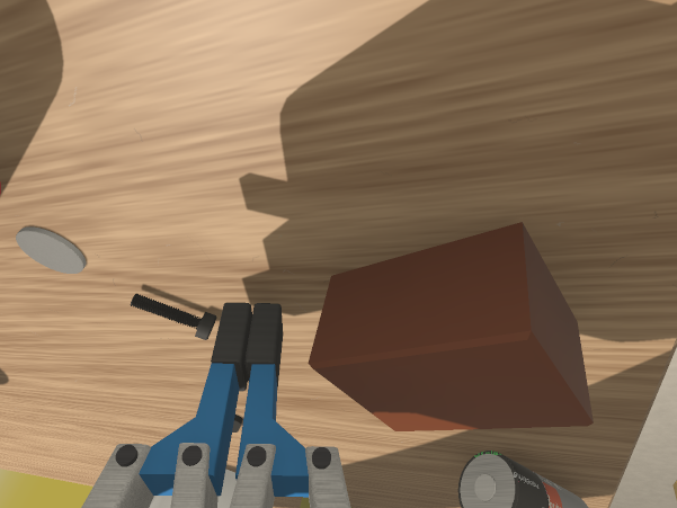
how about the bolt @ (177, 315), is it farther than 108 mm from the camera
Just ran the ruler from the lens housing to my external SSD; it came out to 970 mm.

yep

